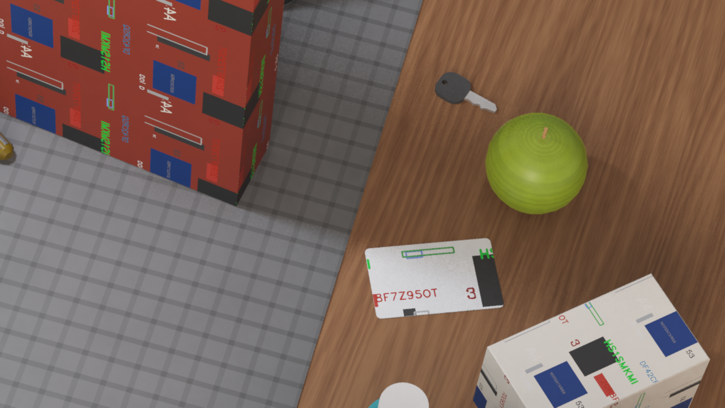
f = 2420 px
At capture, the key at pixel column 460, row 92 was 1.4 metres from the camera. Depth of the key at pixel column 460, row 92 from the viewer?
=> 1.4 metres
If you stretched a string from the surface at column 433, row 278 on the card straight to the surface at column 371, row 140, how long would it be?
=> 0.1 metres
